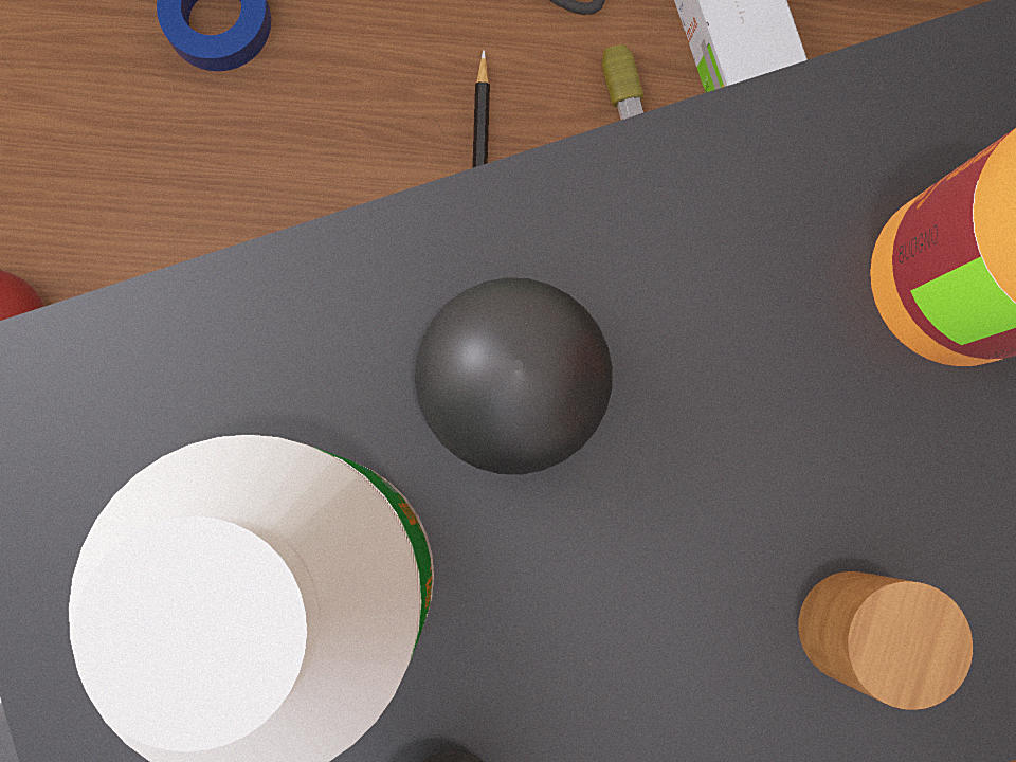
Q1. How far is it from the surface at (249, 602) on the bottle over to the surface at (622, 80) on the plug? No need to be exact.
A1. 0.53m

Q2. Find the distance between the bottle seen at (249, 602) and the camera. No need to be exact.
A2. 0.15m

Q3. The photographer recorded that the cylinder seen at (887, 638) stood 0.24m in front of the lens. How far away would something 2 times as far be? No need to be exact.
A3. 0.48m

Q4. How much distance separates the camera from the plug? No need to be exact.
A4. 0.64m

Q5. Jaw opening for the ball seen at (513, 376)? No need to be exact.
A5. 0.04m

